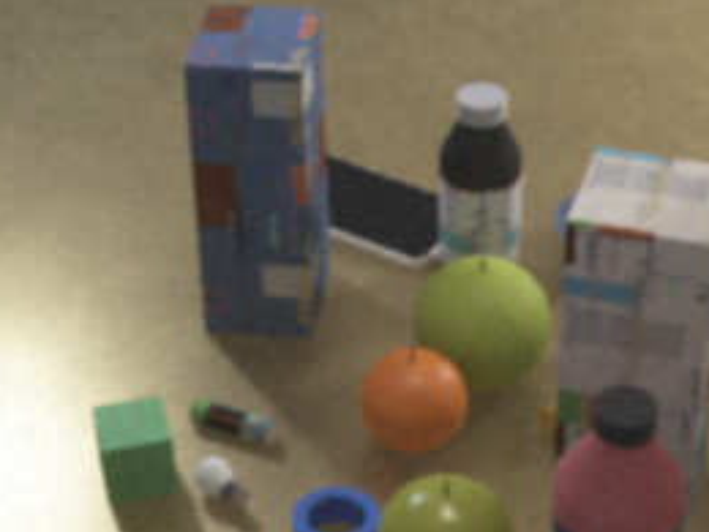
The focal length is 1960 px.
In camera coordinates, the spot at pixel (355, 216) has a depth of 129.2 cm.
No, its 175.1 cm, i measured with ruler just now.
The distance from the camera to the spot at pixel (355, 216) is 175.1 cm.
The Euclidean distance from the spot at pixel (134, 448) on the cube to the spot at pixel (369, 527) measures 18.4 cm.
